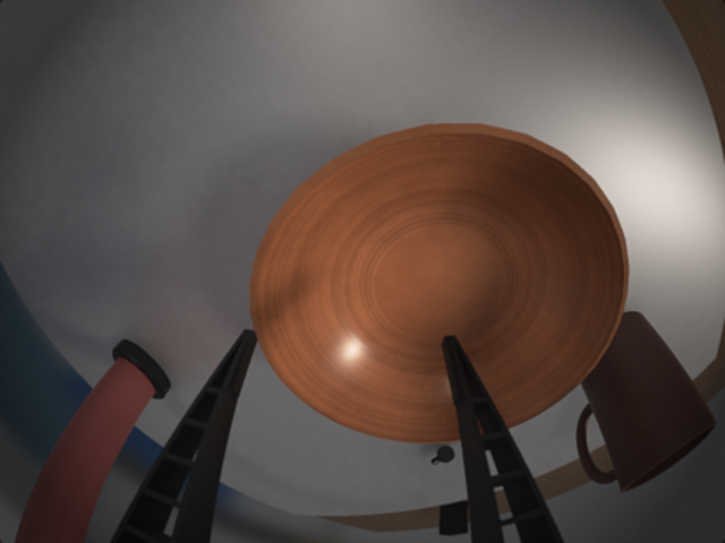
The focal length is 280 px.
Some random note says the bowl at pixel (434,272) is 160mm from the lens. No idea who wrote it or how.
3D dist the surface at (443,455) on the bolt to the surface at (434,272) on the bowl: 209mm
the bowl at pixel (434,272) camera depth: 145mm
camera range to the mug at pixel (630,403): 100mm
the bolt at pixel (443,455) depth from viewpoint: 233mm
